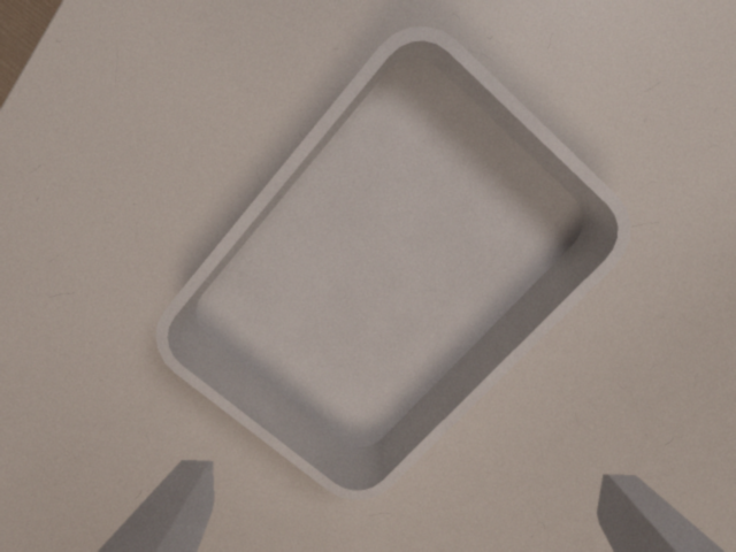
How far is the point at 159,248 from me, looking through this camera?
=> 0.314 metres
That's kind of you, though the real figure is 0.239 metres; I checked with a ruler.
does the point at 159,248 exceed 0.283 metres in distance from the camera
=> No
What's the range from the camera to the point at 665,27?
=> 0.214 metres
